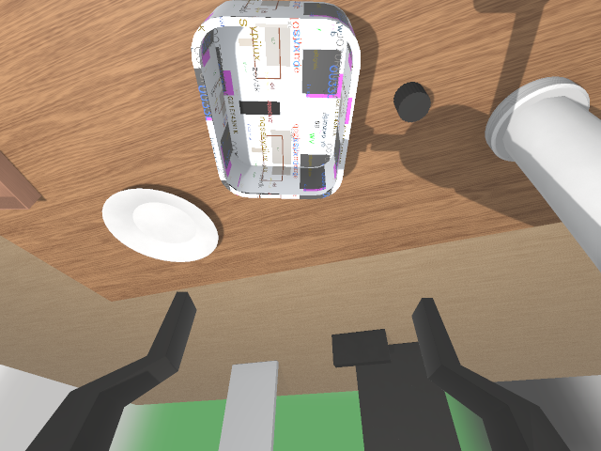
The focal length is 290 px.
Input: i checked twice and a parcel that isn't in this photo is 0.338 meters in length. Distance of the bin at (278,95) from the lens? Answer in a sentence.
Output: Its depth is about 0.306 meters.
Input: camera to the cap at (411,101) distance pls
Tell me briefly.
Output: Roughly 0.287 meters.
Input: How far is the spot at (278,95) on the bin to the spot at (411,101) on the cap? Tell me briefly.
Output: roughly 0.135 meters
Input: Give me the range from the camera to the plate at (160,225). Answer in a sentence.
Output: The camera is 0.458 meters from the plate at (160,225).
